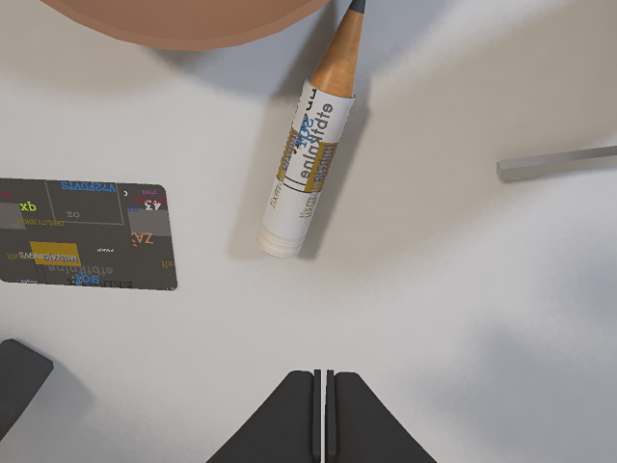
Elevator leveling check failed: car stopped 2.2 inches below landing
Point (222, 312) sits 9.6 inches from the camera.
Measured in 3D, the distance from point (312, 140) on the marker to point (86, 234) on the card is 4.6 inches.
